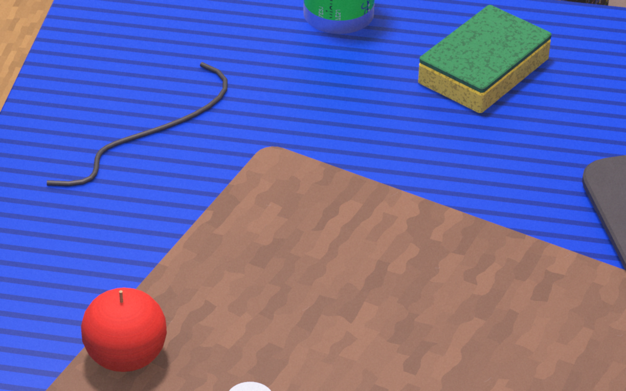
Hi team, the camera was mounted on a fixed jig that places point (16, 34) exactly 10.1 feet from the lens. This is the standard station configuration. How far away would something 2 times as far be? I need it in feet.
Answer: 20.2
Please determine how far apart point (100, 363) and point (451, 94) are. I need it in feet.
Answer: 1.4
